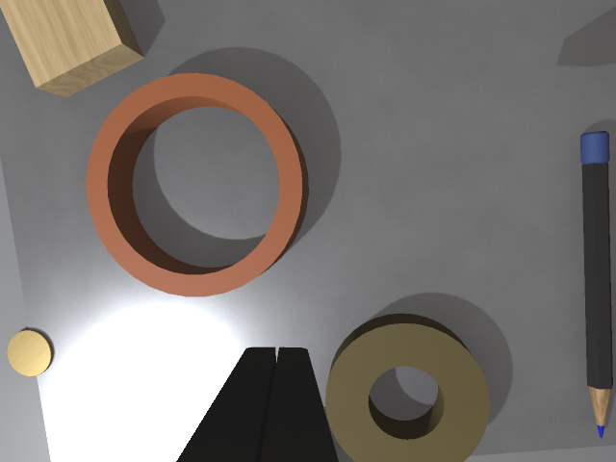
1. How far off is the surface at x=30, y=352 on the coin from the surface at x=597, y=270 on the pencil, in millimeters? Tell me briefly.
About 267 millimeters, straight-line.
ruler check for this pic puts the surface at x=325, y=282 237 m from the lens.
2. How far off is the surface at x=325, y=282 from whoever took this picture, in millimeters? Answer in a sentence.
About 237 millimeters, going by the photo. Is 237 m a typo?
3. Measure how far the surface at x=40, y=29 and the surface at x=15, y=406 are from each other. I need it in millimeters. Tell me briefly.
Around 185 millimeters, point to point.
